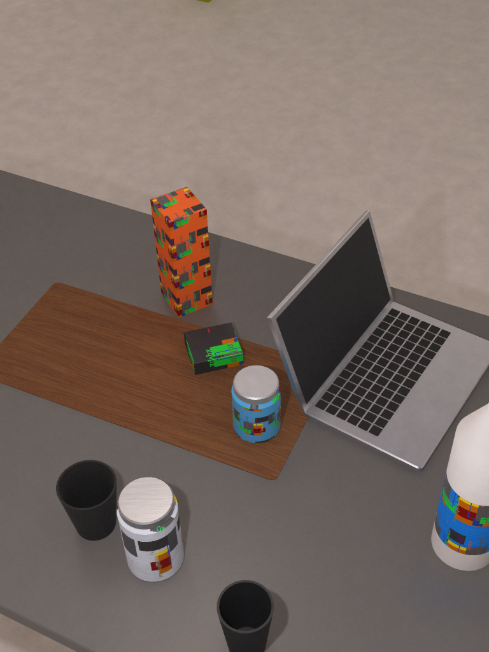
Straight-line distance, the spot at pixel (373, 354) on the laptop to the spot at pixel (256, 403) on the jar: 272 mm.
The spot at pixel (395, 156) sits 3194 mm from the camera.
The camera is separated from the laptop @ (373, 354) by 1473 mm.
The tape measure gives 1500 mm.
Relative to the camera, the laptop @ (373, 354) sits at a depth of 1500 mm.
